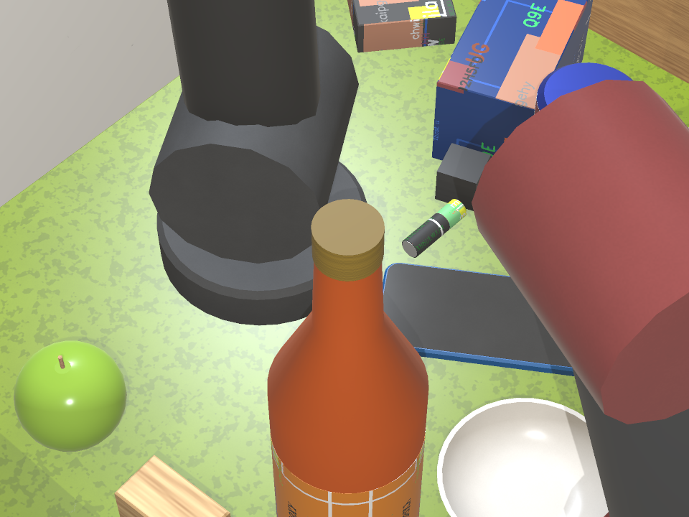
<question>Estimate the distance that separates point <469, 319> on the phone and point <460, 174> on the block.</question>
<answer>approx. 10.7 cm</answer>
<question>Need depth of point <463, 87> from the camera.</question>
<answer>approx. 96.4 cm</answer>
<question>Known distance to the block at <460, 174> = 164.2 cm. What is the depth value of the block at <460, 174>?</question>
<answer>164.2 cm</answer>
